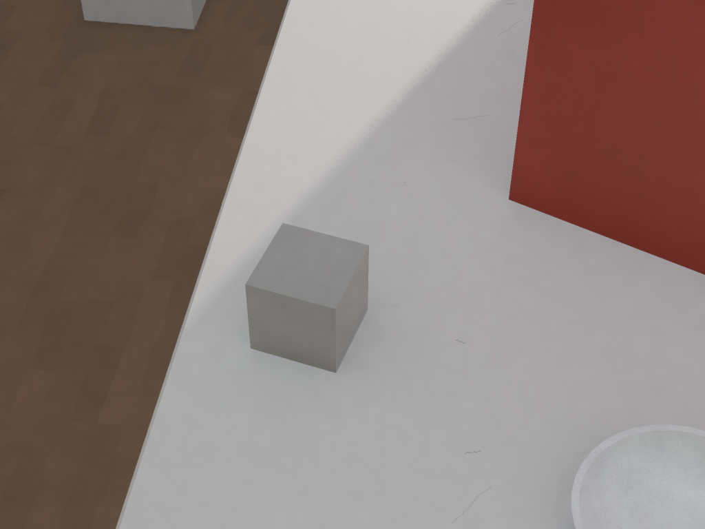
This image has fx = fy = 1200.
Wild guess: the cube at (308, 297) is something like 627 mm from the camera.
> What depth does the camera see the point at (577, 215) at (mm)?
About 608 millimeters.
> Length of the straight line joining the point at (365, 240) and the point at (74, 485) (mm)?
About 968 millimeters.
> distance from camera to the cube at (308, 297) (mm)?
About 517 millimeters.
